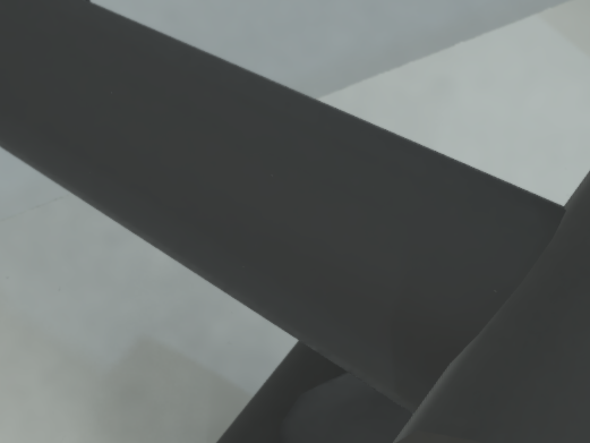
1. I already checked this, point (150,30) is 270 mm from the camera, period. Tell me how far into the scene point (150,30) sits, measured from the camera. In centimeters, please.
27 cm.
